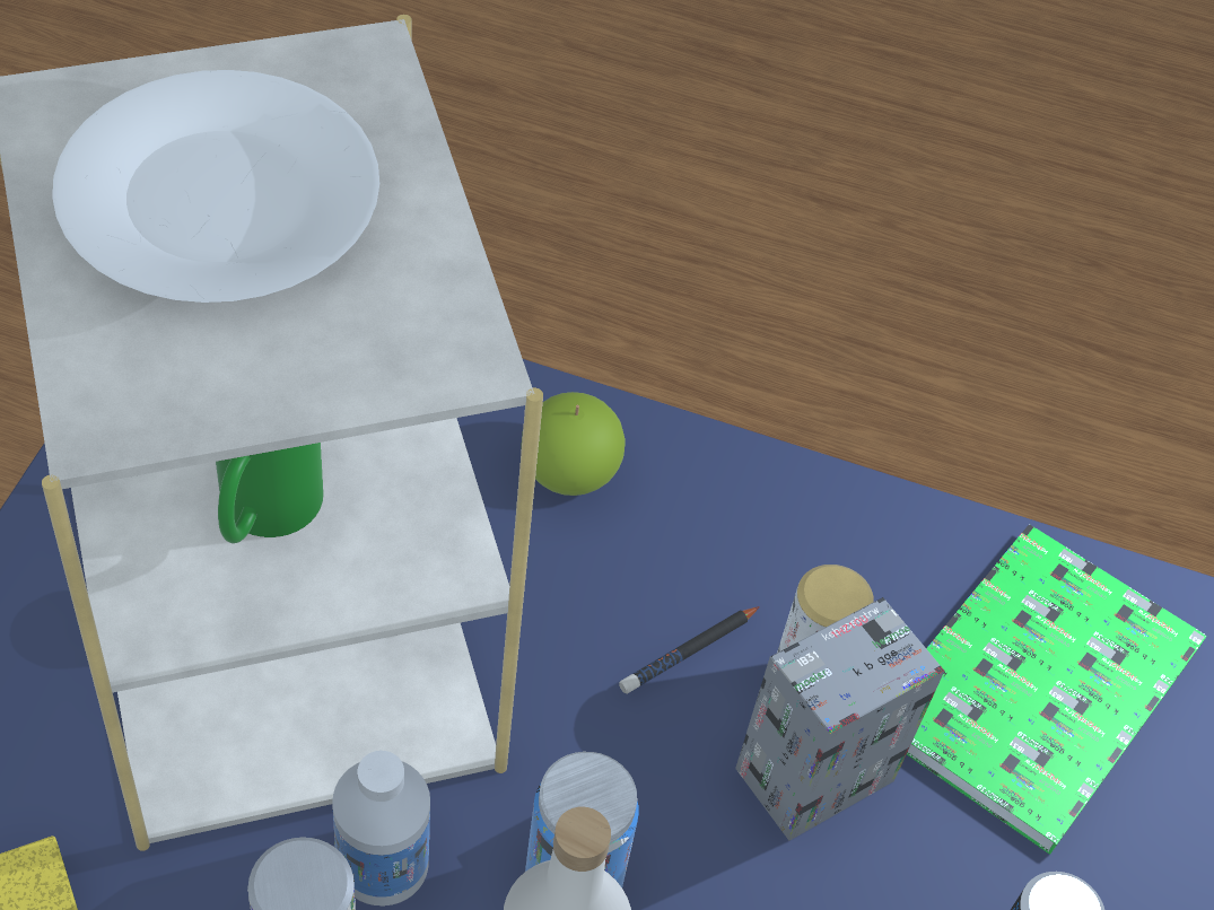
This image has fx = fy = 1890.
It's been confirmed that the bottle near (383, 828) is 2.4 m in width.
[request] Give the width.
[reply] About 2.4 inches, going by the photo. Is 2.4 m a typo?
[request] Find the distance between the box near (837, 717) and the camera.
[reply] 48 inches
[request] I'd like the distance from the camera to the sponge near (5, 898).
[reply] 49.9 inches
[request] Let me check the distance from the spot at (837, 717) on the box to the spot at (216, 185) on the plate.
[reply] 20.3 inches
